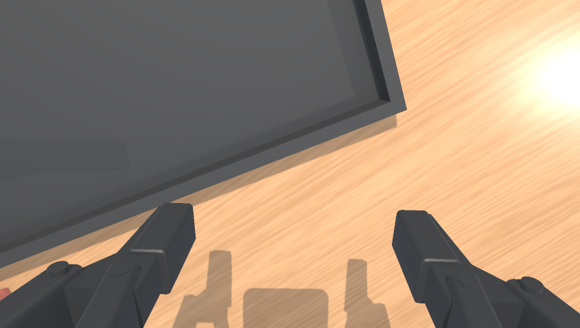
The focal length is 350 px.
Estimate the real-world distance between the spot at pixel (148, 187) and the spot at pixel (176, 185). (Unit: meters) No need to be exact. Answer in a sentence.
Measured in 3D, the distance from the spot at pixel (148, 187) to the spot at pixel (176, 185) is 0.02 m.
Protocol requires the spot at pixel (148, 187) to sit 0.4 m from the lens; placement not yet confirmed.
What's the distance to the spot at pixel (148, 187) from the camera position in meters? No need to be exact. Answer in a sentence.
The z-distance from the camera to the spot at pixel (148, 187) is 0.19 m.
